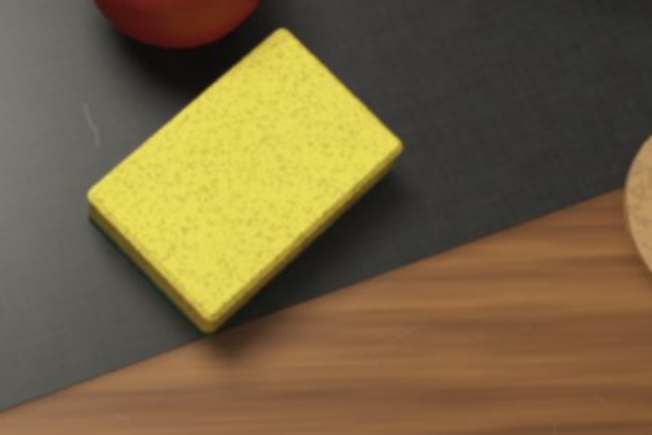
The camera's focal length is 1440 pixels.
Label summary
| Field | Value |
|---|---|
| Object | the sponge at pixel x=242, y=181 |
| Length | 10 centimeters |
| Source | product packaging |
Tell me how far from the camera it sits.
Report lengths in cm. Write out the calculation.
True size ≈ 10.0 cm (from the question)
Endpoints: (139, 273), (342, 87)
Apparent size = √((342 - 139)² + (273 - 87)²) = 275 px
Distance = focal length · true size / apparent size = 1440 · 10.0 / 275 = 52.4 cm
